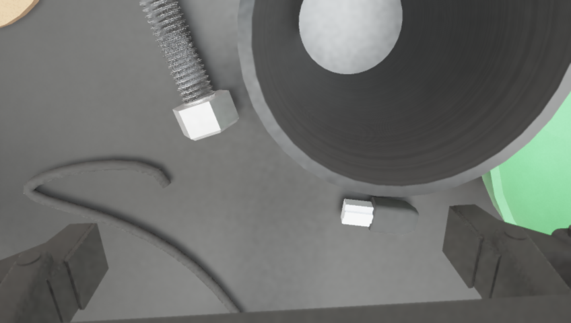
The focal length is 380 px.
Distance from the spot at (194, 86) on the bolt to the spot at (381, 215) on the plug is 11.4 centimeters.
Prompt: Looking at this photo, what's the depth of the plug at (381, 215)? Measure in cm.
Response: 19.8 centimeters

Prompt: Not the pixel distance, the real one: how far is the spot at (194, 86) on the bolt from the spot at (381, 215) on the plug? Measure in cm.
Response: 11.4 centimeters

